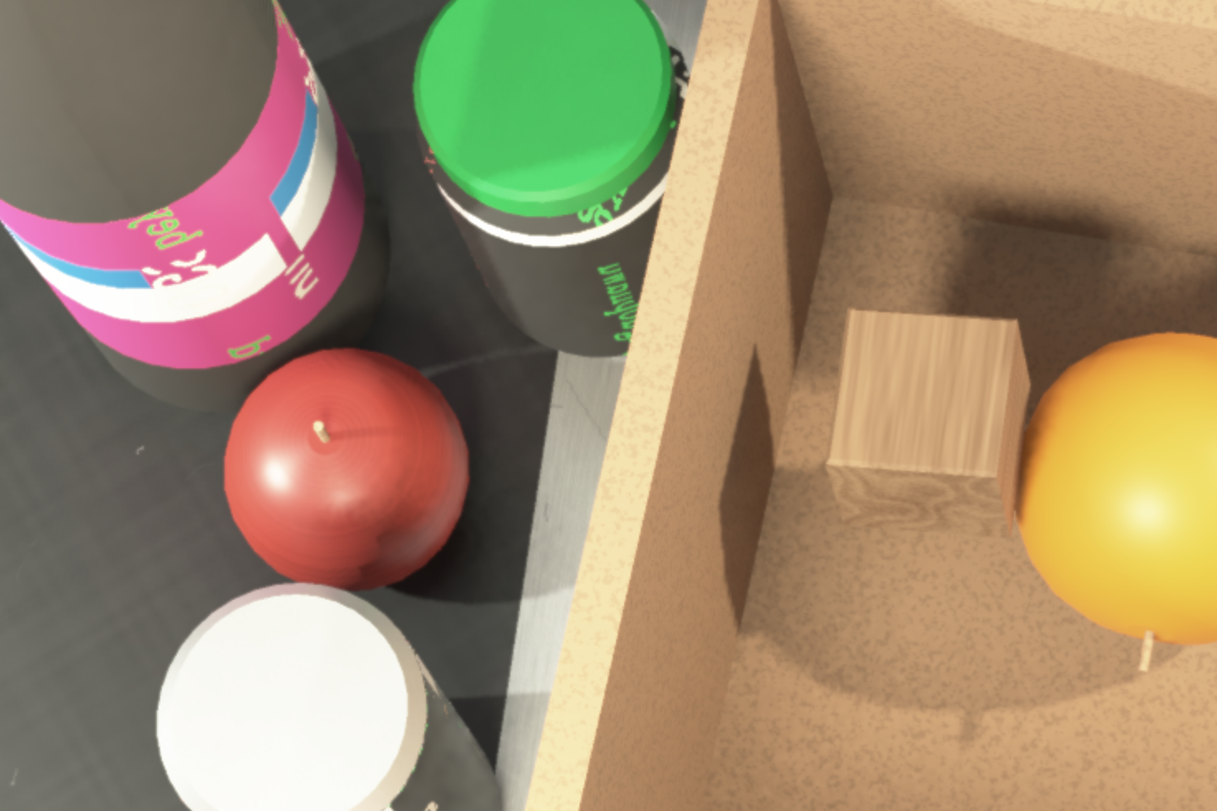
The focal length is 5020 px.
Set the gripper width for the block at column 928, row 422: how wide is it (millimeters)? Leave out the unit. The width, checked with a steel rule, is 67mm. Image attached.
67
